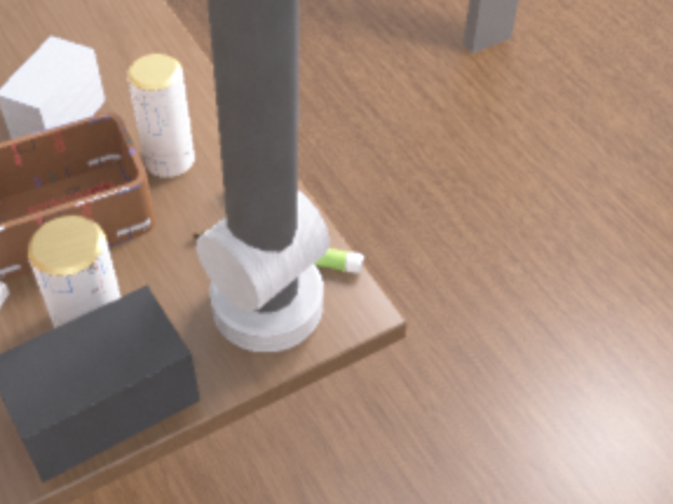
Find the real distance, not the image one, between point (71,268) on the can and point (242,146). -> Around 203 millimeters.
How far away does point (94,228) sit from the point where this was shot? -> 851 millimeters or so.
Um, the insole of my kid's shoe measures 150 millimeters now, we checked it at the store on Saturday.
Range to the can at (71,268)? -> Depth: 825 millimeters.
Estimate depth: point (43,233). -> The camera is 847 millimeters from point (43,233).
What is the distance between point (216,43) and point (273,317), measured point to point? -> ~312 millimeters
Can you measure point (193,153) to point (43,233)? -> Roughly 266 millimeters.
